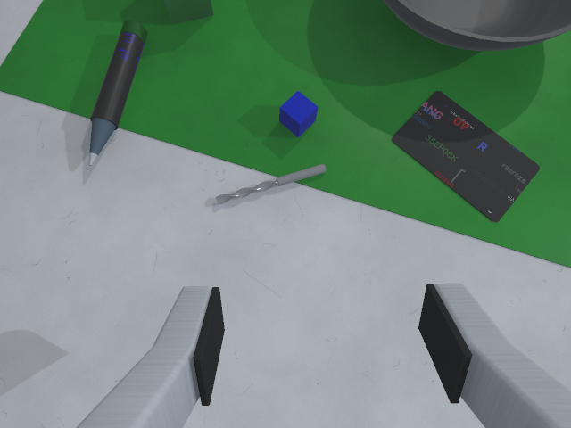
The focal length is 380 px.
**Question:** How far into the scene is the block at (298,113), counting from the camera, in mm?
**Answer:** Depth: 238 millimetres.

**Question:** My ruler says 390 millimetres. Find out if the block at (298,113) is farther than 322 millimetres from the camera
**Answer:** yes

